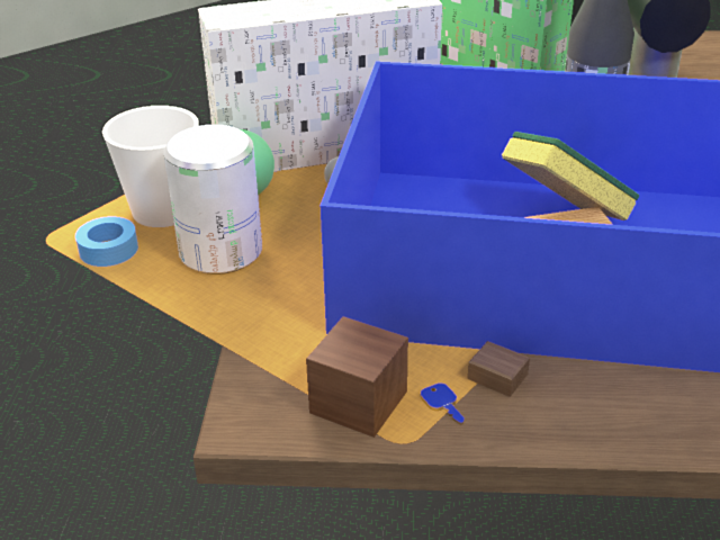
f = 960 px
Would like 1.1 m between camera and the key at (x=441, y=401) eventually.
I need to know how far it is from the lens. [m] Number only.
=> 0.69
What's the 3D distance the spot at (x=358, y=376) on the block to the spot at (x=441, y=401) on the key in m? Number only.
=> 0.08
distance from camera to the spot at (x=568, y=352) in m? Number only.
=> 0.73
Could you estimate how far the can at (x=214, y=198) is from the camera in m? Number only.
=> 0.78
